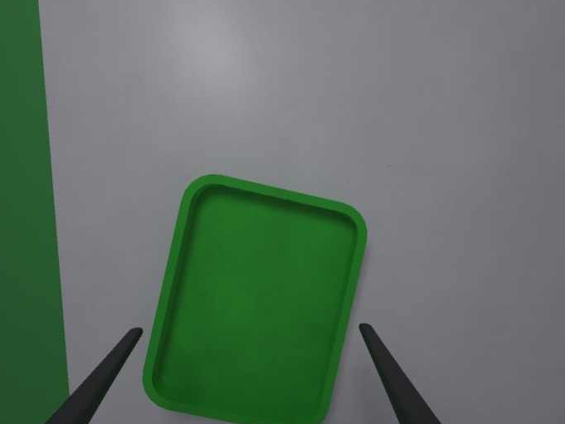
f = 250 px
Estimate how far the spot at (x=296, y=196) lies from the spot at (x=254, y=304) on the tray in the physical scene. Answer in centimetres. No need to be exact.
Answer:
approx. 8 cm
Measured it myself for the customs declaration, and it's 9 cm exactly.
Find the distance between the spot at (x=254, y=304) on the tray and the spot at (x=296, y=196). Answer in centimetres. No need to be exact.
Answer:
9 cm
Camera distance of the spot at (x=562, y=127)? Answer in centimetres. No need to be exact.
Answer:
approx. 21 cm
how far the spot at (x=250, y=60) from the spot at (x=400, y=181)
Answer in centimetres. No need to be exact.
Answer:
approx. 15 cm
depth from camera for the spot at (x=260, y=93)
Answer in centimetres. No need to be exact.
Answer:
approx. 19 cm
